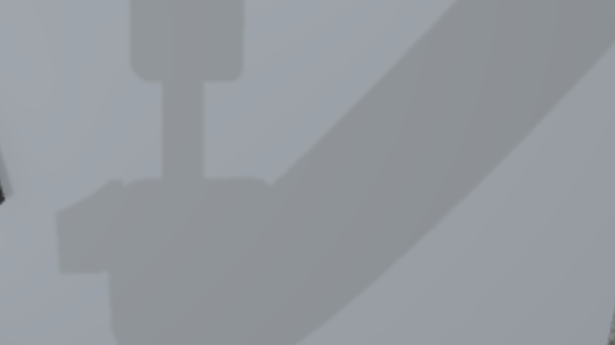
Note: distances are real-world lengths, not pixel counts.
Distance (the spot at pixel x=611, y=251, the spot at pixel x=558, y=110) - 8 centimeters
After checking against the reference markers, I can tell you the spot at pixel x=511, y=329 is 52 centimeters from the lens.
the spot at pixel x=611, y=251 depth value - 50.9 centimeters
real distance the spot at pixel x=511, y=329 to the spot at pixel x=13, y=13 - 31.1 centimeters
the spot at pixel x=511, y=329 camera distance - 52 centimeters
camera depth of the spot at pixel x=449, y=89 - 47.6 centimeters
